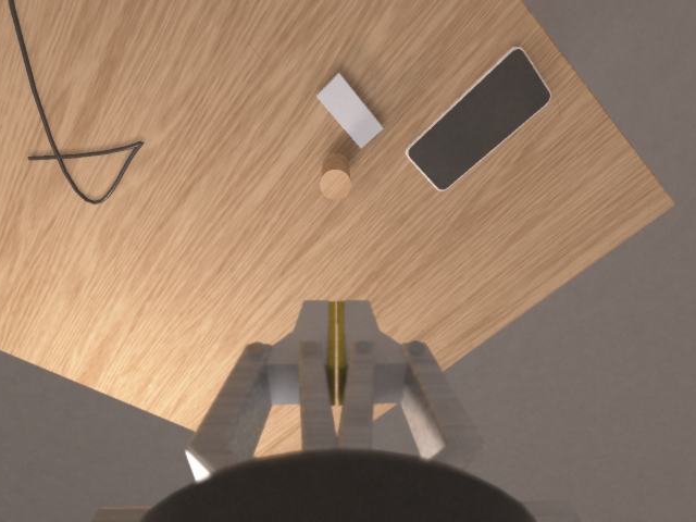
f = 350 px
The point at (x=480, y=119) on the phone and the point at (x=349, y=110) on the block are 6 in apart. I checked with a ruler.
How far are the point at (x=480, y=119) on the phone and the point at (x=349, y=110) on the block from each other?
6 in
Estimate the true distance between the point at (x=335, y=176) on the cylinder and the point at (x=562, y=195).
roughly 12 in
